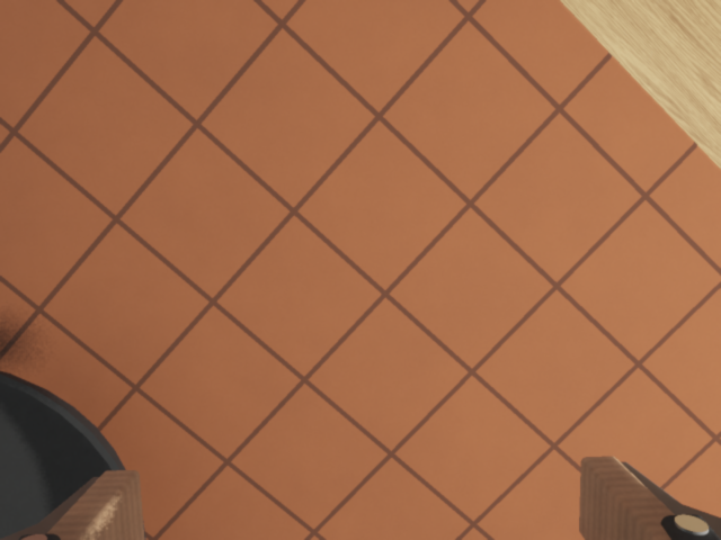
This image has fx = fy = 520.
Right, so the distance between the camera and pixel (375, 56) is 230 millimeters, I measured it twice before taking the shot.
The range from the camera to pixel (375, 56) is 230 millimeters.
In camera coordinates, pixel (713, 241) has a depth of 245 millimeters.
